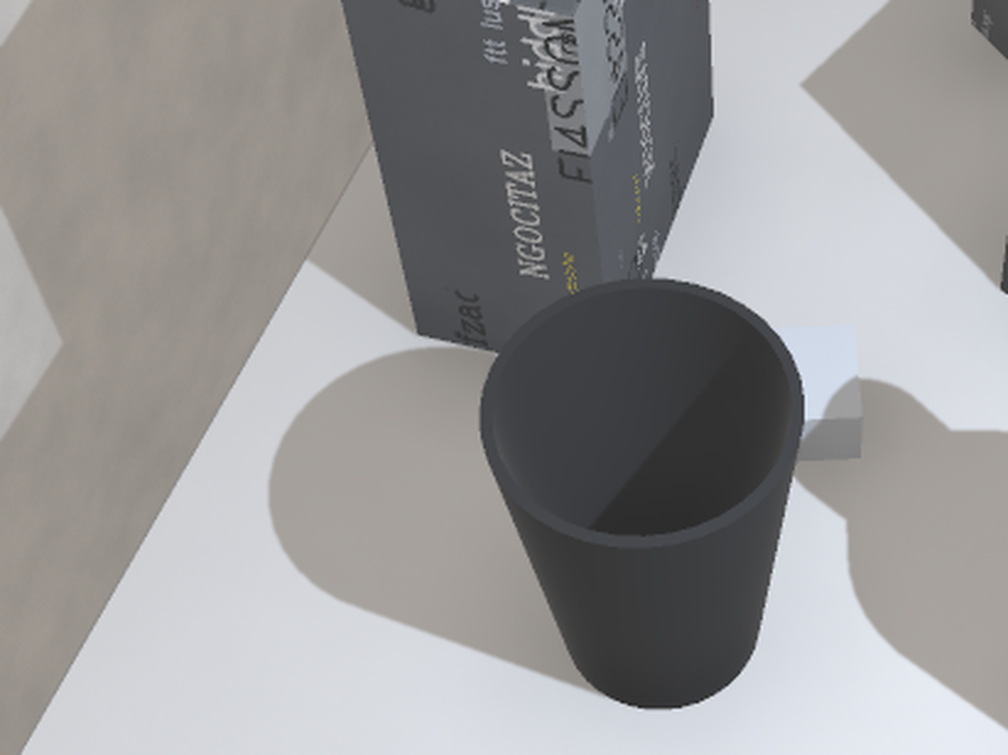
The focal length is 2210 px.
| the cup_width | 0.07 m |
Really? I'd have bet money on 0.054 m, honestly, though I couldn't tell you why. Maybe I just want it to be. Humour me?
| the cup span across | 0.07 m |
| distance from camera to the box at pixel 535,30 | 0.52 m |
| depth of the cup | 0.571 m |
